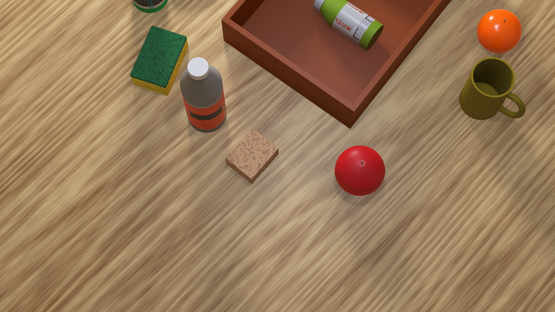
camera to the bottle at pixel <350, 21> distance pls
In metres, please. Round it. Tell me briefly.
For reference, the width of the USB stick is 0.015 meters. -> That's 1.5 meters.
